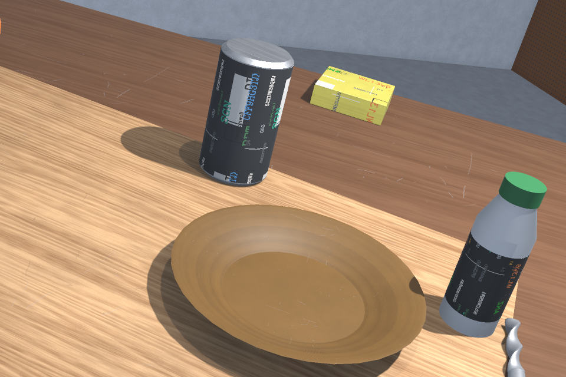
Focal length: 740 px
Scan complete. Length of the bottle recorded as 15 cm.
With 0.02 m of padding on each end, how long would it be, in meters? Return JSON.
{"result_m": 0.19}

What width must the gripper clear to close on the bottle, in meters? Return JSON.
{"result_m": 0.051}

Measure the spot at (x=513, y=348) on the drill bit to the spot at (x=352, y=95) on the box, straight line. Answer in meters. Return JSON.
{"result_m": 0.501}

